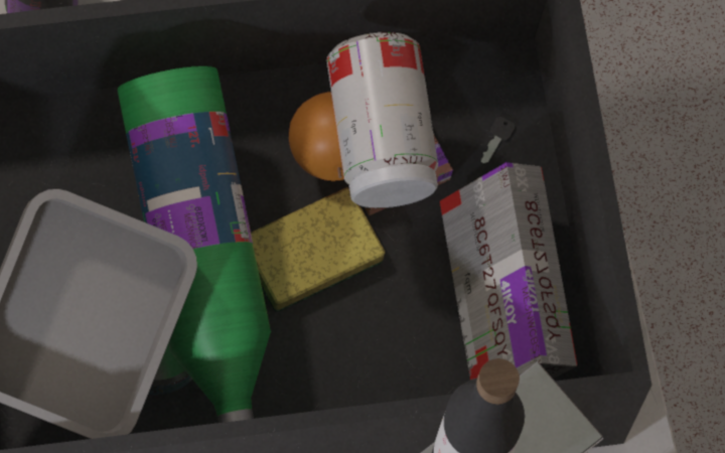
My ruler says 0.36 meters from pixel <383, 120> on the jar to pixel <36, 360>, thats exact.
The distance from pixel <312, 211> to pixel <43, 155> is 0.25 meters.
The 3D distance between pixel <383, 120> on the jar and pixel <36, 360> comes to 0.36 meters.
